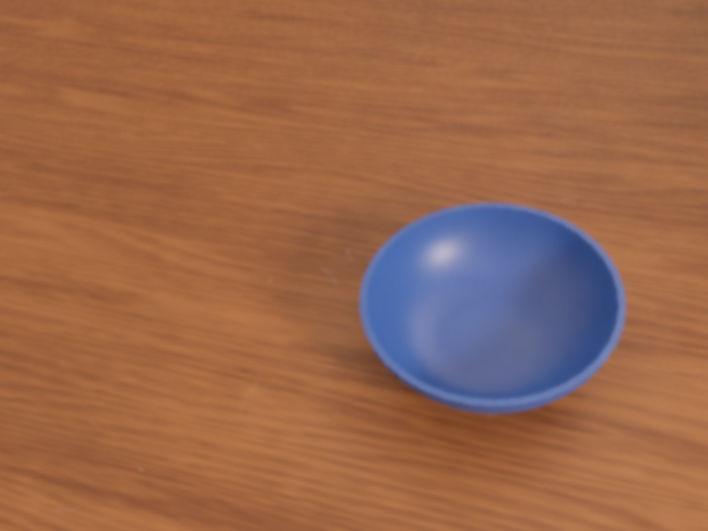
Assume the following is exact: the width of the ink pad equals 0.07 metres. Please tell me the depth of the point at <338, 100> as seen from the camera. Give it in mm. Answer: Approx. 485 millimeters.
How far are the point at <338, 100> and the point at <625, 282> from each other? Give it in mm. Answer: Approx. 225 millimeters.
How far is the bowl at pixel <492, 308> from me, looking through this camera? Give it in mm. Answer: Approx. 350 millimeters.
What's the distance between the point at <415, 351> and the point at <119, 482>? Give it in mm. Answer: Approx. 141 millimeters.
